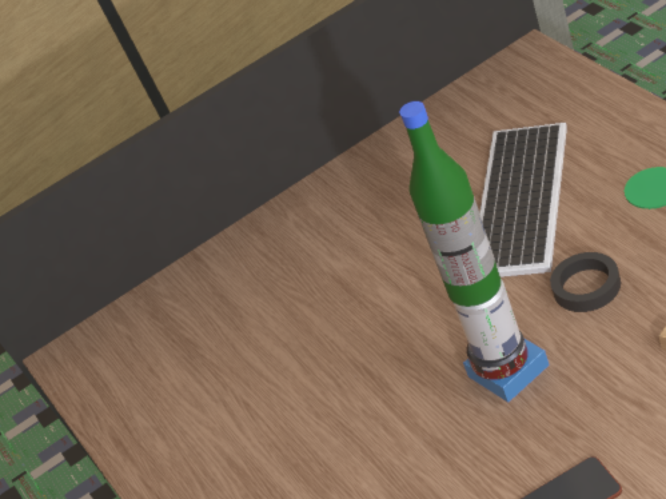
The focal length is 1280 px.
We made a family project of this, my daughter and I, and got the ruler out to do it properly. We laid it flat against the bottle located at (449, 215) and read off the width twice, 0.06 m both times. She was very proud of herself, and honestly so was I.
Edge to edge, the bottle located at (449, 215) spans 0.06 m.
